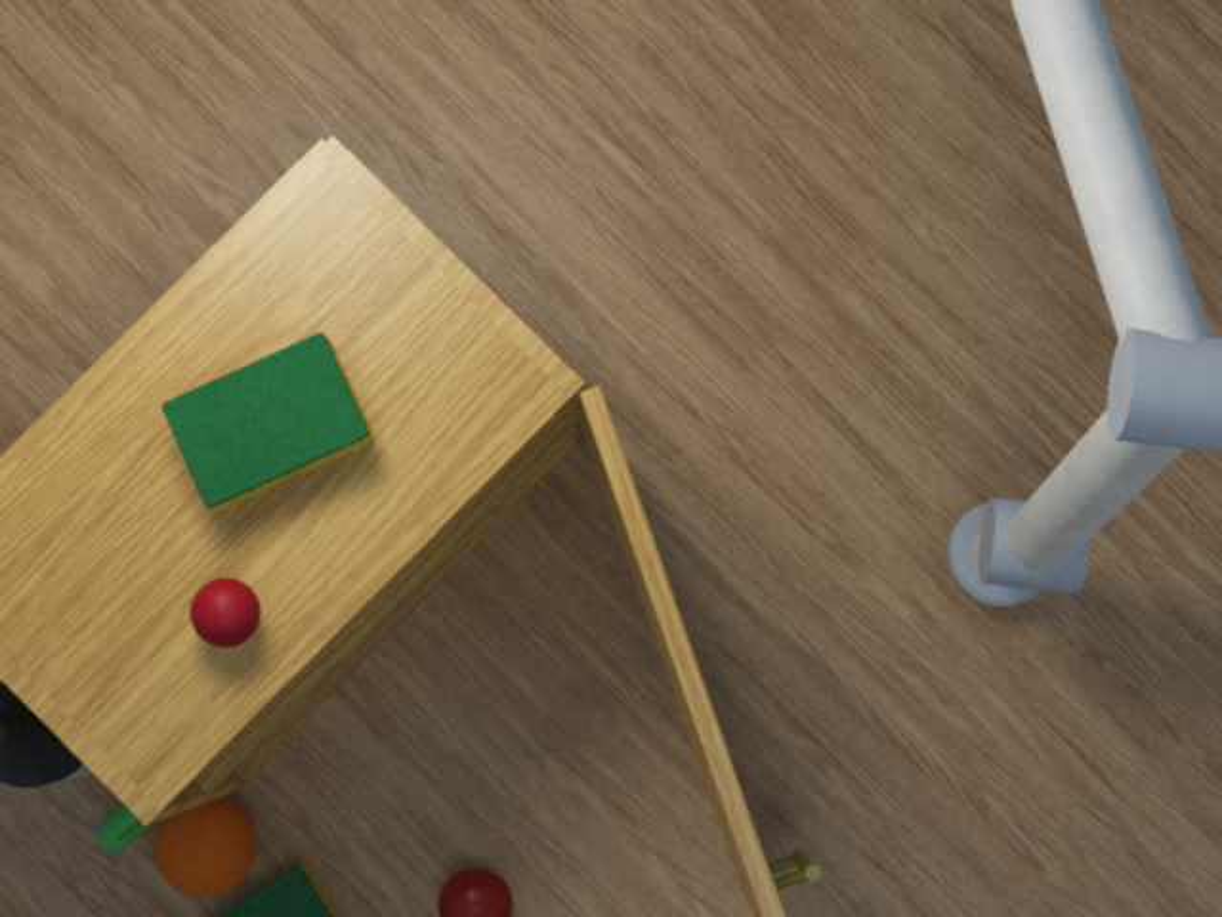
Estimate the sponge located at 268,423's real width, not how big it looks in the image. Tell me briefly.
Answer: About 0.07 meters.
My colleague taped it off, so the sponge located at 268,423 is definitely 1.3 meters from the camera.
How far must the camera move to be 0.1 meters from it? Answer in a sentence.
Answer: That would be 1.2 meters.
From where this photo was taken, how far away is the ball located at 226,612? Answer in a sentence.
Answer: The camera is 1.29 meters from the ball located at 226,612.
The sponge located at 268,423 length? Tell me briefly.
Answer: 0.11 meters.
